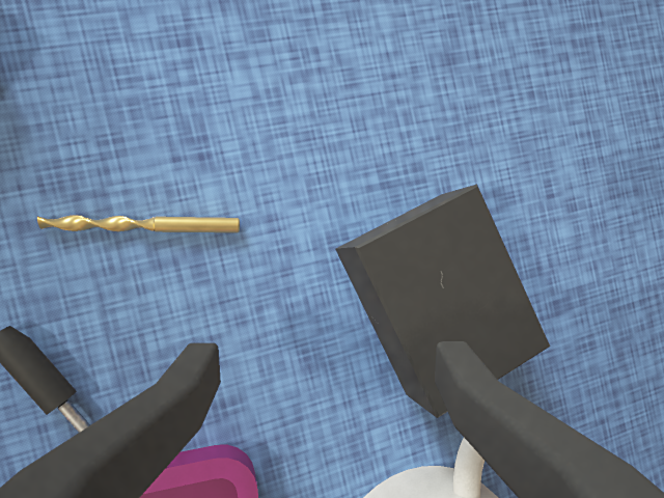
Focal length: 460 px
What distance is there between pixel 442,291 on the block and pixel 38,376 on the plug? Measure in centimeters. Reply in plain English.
Straight-line distance, pixel 442,291 on the block to pixel 38,376 on the plug: 13.9 cm.
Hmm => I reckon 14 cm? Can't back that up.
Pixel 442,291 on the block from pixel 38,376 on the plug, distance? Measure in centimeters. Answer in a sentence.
The 3D distance between pixel 442,291 on the block and pixel 38,376 on the plug comes to 13.9 cm.
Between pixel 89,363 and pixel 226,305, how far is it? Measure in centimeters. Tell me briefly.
The distance from pixel 226,305 to pixel 89,363 is 5.2 cm.
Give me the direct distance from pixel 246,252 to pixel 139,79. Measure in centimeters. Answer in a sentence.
A straight line from pixel 246,252 to pixel 139,79 would be 7.5 cm long.
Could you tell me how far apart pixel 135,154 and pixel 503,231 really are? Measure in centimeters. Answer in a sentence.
A string stretched from pixel 135,154 to pixel 503,231 would measure 15.5 cm.
